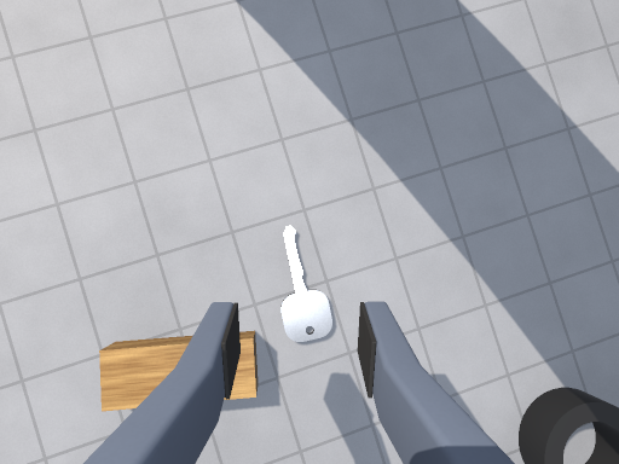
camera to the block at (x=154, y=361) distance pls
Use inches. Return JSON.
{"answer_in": 6.4}

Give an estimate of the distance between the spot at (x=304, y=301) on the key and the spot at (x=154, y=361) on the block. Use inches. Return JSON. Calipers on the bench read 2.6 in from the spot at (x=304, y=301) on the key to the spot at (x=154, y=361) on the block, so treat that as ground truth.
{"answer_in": 2.6}

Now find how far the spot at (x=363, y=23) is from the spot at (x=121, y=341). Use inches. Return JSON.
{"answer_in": 7.2}

